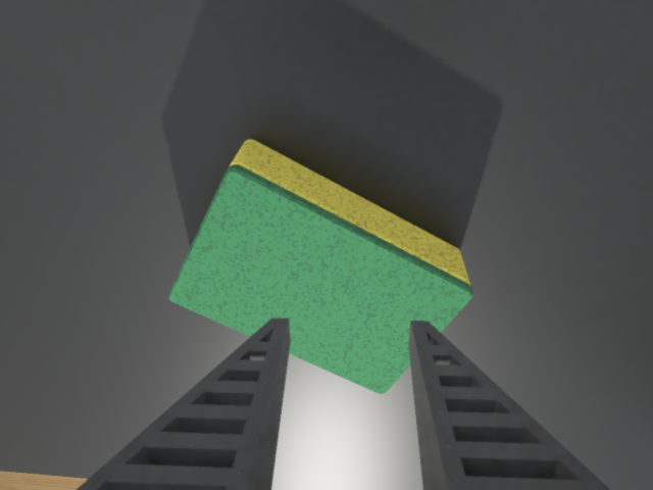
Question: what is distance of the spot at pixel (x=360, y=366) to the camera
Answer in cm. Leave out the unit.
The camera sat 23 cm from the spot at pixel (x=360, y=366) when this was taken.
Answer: 23

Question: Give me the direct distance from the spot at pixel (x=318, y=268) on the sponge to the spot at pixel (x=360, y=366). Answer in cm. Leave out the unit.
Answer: 5.8

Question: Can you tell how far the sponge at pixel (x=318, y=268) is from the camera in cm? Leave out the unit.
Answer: 20.3

